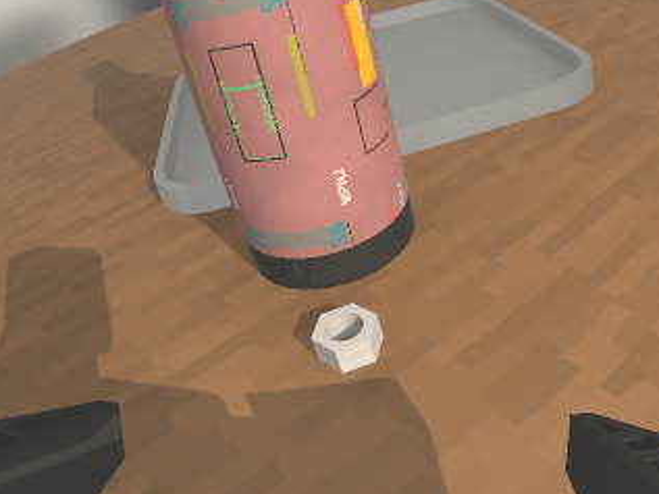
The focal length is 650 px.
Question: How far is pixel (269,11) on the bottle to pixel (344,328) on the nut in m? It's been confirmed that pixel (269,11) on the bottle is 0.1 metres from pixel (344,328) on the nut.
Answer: 0.1

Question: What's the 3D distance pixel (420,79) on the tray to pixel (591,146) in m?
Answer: 0.126

